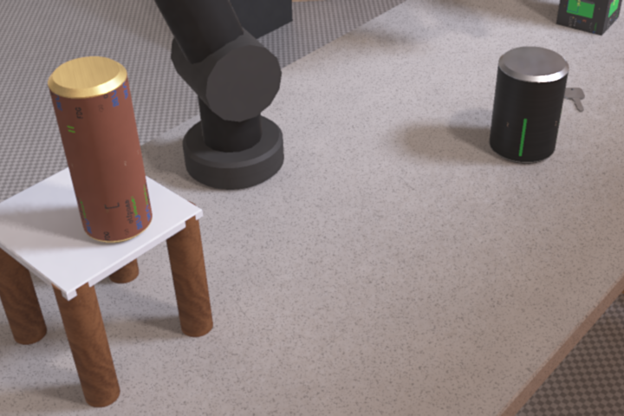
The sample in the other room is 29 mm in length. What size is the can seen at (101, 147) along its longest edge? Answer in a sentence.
That's around 140 mm.
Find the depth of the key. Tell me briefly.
1068 mm or so.
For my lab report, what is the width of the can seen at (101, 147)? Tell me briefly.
Just about 52 mm.
